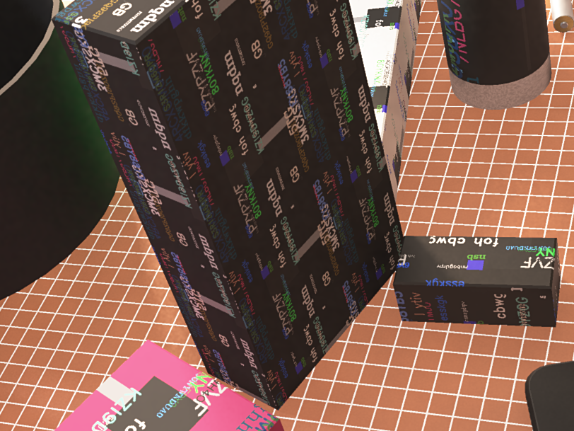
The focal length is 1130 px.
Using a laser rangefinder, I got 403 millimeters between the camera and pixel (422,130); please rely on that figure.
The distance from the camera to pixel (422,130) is 403 millimeters.
